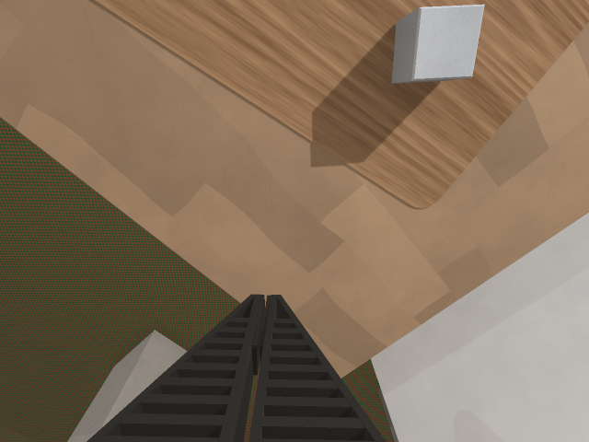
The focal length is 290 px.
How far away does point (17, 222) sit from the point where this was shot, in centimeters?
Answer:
110.1 cm
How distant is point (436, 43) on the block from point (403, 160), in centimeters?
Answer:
7.8 cm
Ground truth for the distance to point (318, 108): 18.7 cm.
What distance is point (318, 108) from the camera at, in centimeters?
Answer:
18.7 cm
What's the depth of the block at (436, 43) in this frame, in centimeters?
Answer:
14.7 cm
